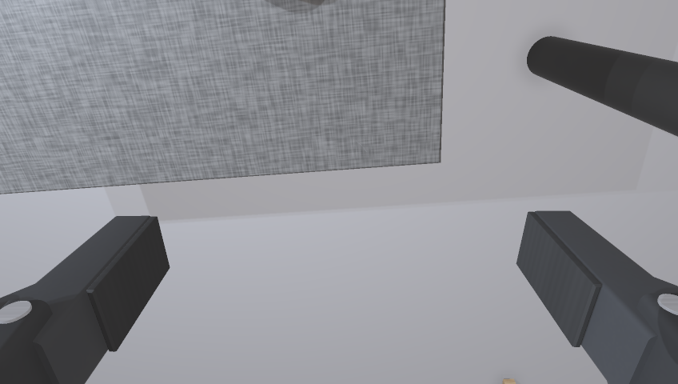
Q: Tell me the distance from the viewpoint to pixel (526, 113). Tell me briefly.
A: That's 986 millimetres.
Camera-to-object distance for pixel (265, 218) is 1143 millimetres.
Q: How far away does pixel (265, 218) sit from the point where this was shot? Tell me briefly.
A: Using the given value, 1143 millimetres.
